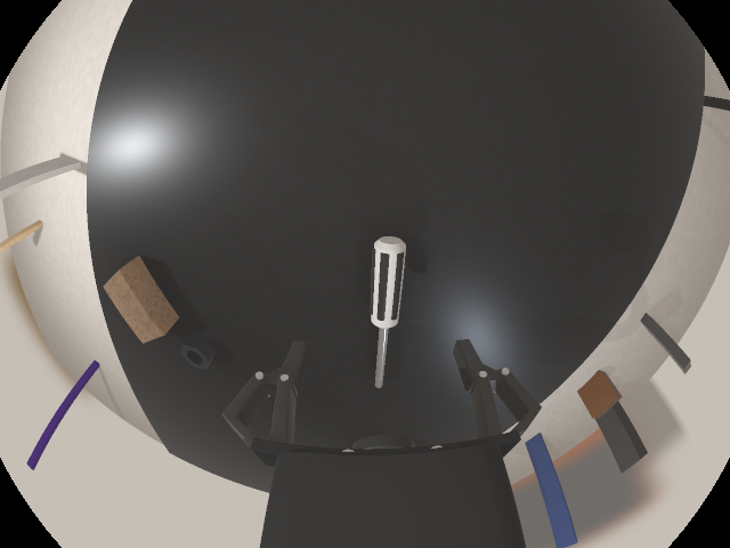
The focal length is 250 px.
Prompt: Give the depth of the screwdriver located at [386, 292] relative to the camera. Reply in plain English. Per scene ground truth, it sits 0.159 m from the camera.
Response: 0.159 m from the camera.

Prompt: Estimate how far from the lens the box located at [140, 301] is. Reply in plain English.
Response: 0.161 m.

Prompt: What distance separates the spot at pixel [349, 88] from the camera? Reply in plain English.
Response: Depth: 0.119 m.

